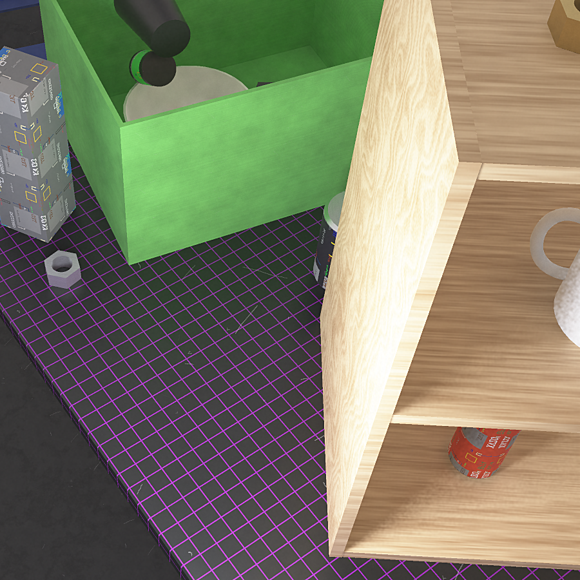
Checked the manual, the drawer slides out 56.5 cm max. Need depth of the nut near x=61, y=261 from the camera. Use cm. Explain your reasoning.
Actual size ≈ 3.9 cm
Edge pixels: (46, 273), (79, 265)
Apparent size = √((79 - 46)² + (273 - 265)²) = 34 px
Focal length ≈ 930 px
Depth = focal length × actual size / apparent size = 930 × 3.9 / 34 = 106.7 cm
